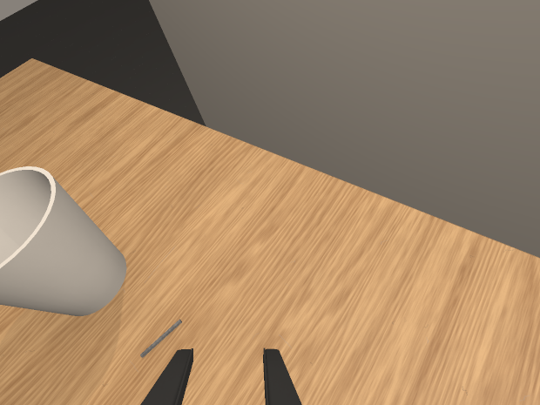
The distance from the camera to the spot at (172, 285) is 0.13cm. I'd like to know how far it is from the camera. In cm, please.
I think there's been a mix-up: it looks like 24.2cm, not 0.13cm.
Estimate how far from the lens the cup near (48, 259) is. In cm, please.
About 17.6cm
